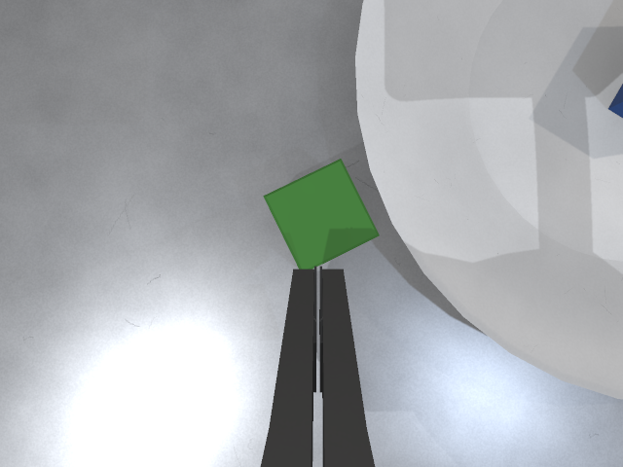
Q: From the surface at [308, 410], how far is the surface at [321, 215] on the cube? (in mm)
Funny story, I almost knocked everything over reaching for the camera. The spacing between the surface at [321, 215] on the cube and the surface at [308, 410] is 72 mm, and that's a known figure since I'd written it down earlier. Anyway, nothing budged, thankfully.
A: 72 mm
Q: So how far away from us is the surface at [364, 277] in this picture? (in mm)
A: about 161 mm
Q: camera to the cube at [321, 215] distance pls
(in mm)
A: about 133 mm
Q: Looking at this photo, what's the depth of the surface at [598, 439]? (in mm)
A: about 160 mm
